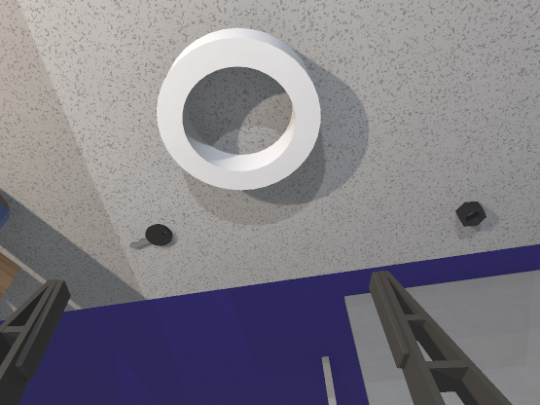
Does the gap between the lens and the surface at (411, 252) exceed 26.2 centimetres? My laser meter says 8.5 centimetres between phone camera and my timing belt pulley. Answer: Yes
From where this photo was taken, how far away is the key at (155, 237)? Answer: 34.7 centimetres
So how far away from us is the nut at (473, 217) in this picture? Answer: 34.4 centimetres
